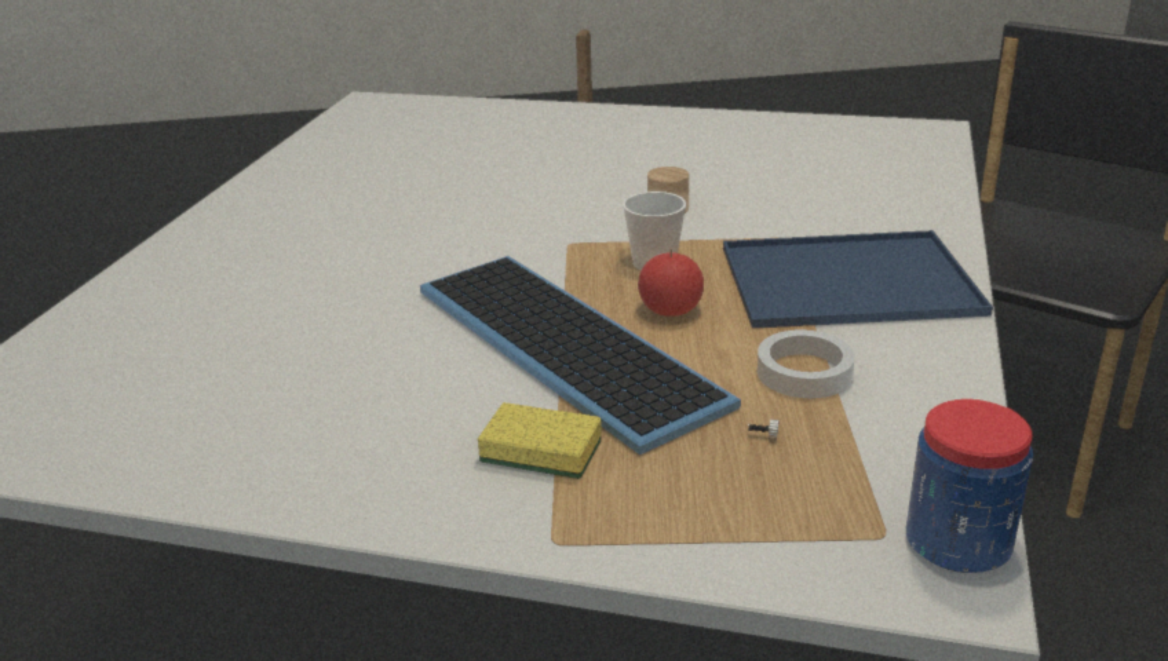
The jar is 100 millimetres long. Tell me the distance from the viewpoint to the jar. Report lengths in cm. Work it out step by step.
Physical span = 10.0 cm (from the question)
Endpoints: (951, 569), (984, 401)
Span in the image = √((984 − 951)² + (569 − 401)²) = 171 px
Focal length ≈ 1110 px
Depth = focal length × physical span ÷ span in the image = 1110 × 10.0 ÷ 171 = 64.9 cm
